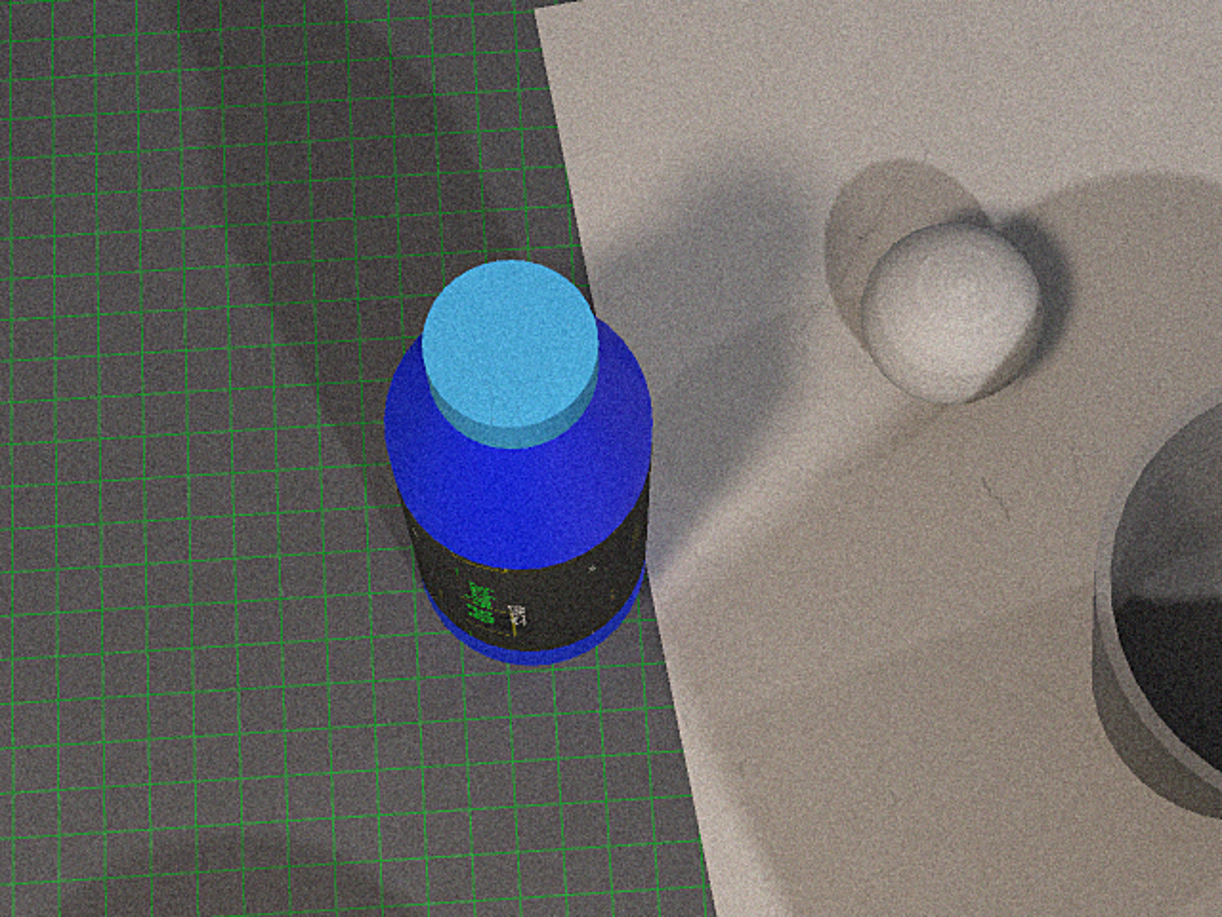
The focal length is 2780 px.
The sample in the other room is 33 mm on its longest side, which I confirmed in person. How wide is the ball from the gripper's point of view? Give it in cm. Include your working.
Depth: about 60.0 cm
Edge pixels: (870, 354), (1032, 273)
Apparent size = sqrt((1032 - 870)^2 + (354 - 273)^2) = 181 px
Physical size = depth * apparent size / focal length = 60.0 * 181 / 2780 = 3.9 cm
